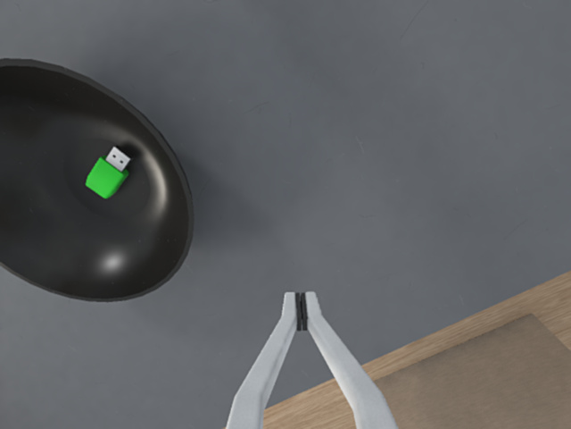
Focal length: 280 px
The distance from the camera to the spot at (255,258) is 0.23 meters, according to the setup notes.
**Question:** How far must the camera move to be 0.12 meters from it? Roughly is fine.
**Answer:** 0.11 meters.

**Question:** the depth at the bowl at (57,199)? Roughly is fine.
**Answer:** 0.2 meters.

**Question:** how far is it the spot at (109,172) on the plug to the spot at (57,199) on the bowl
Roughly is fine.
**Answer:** 0.05 meters.

